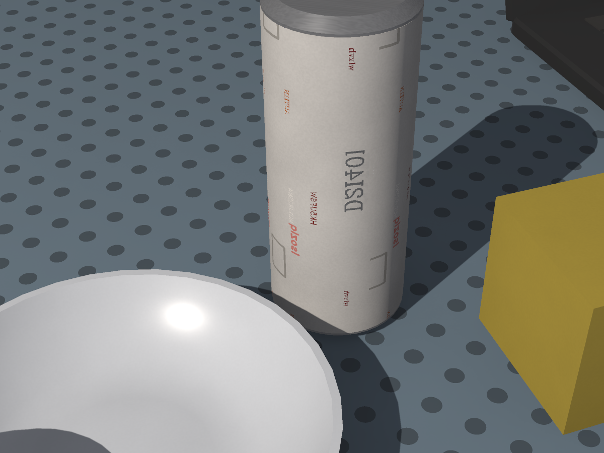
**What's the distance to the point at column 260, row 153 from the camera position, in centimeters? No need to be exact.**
around 47 cm

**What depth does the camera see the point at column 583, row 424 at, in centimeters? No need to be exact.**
around 33 cm

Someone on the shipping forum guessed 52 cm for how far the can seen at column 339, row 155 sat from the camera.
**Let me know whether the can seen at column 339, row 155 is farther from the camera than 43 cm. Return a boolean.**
false

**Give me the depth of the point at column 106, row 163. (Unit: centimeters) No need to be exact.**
around 46 cm

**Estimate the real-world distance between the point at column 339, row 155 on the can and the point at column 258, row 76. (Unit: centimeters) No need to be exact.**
around 23 cm

